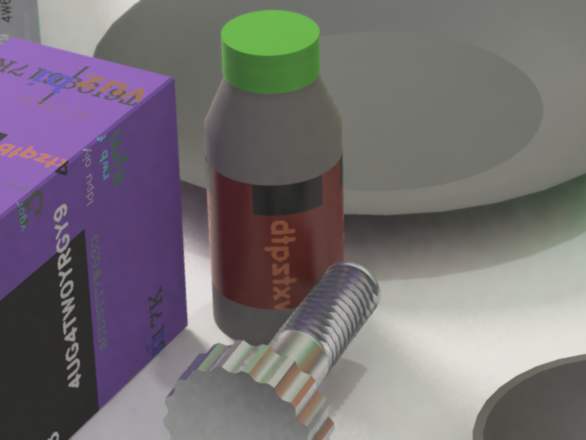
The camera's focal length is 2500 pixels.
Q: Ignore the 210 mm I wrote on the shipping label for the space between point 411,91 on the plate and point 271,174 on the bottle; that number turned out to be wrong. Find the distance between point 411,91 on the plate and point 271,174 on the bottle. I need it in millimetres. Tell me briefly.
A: They're about 179 mm apart.
